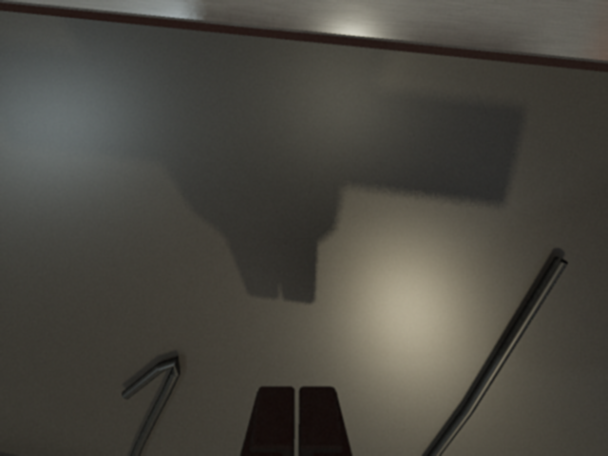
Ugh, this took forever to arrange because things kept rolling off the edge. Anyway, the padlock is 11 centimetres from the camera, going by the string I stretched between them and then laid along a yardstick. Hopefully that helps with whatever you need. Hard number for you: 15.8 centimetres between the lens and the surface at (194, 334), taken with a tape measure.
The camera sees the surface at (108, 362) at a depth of 16.8 centimetres.
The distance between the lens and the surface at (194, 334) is 15.8 centimetres.
